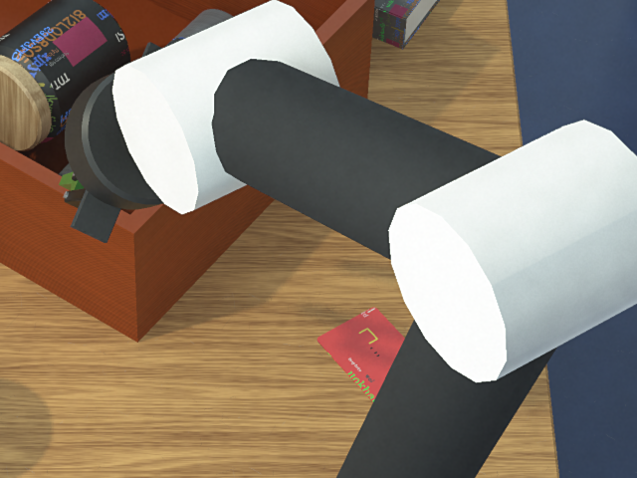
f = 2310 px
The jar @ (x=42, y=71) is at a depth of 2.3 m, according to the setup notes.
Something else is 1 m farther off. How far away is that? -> 3.3 m
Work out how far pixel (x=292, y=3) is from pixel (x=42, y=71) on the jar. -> Approximately 0.31 m
